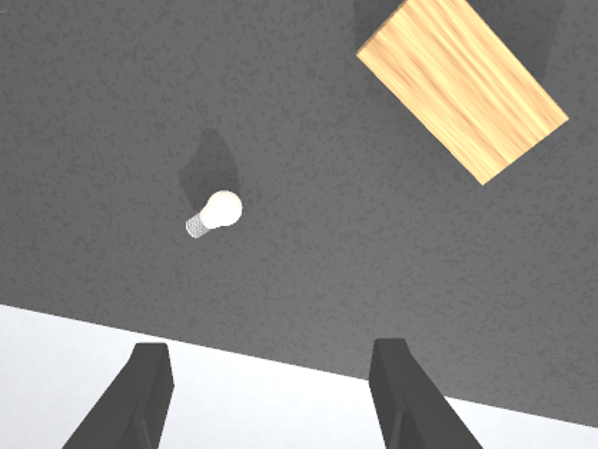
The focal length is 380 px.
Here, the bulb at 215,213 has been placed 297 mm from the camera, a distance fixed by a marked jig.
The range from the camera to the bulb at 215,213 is 297 mm.
